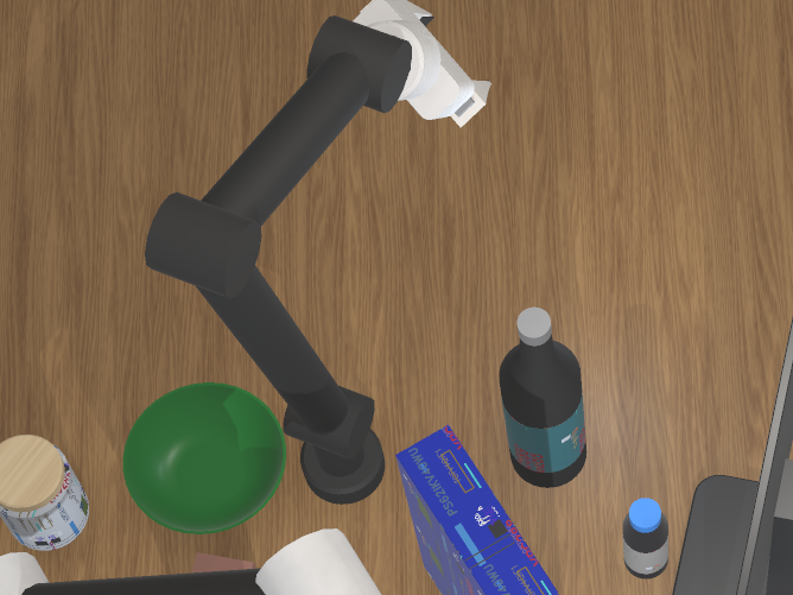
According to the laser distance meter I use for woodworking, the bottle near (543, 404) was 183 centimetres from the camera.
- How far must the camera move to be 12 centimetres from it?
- That comes to 171 centimetres.
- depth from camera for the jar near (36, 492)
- The depth is 188 centimetres.
